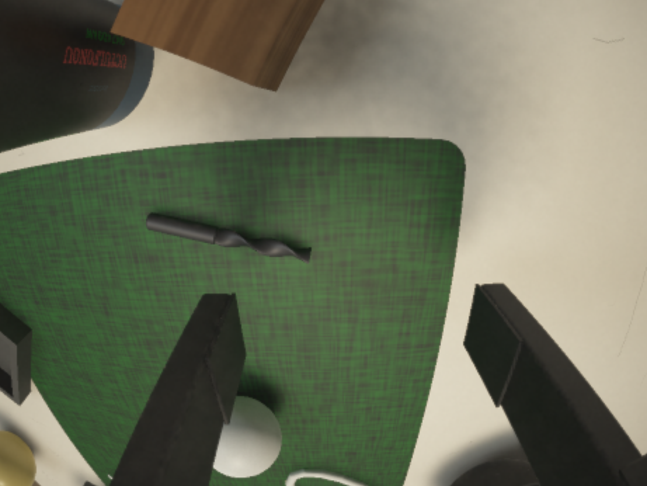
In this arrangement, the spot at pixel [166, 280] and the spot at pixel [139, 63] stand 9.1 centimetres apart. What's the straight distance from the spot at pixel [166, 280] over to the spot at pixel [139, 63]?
9.1 centimetres
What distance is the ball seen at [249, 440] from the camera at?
Approx. 13.8 centimetres
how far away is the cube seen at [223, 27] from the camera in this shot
Approx. 7 centimetres
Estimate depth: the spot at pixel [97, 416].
Approx. 18.8 centimetres
